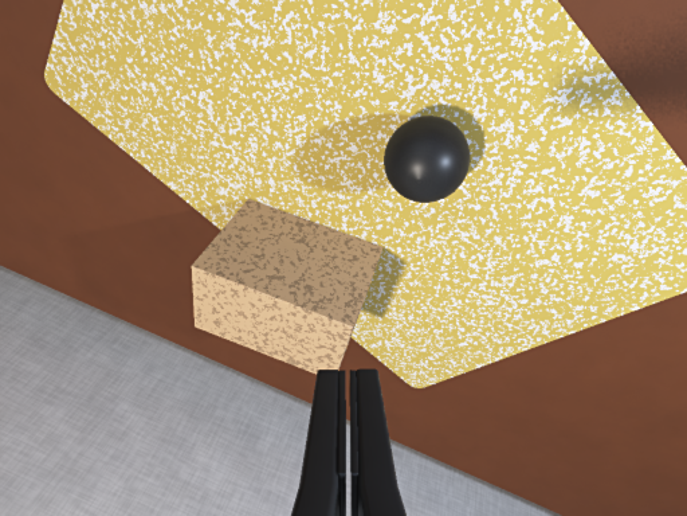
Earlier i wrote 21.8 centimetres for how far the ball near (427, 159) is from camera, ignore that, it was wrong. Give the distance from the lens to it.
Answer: 27.2 centimetres
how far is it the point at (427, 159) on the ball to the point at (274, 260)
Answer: 14.9 centimetres
